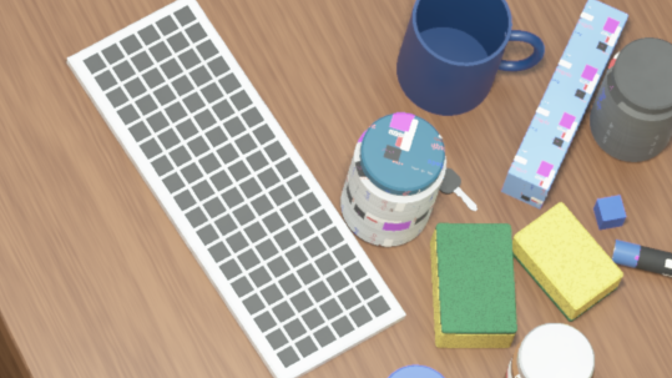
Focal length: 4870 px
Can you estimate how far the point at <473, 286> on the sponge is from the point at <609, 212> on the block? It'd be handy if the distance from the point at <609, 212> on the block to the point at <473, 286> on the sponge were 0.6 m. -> Roughly 0.15 m.
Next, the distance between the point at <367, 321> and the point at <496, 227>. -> 0.14 m or so.
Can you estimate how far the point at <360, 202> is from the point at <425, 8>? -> Estimated: 0.2 m.
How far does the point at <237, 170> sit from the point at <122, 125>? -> Approximately 0.11 m.
